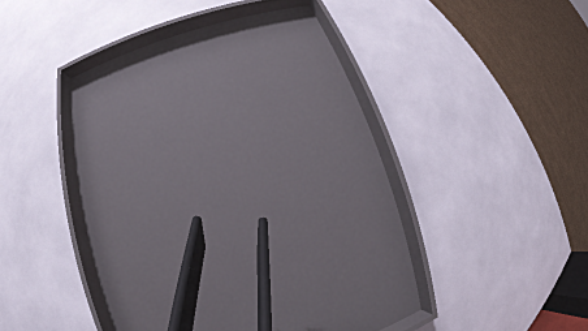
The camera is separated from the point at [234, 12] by 23 cm.
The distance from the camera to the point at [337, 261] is 20 cm.
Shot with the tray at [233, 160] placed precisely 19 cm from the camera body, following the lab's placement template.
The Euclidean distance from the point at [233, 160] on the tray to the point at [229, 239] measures 5 cm.
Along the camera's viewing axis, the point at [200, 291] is 17 cm out.
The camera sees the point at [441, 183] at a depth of 21 cm.
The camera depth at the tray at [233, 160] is 19 cm.
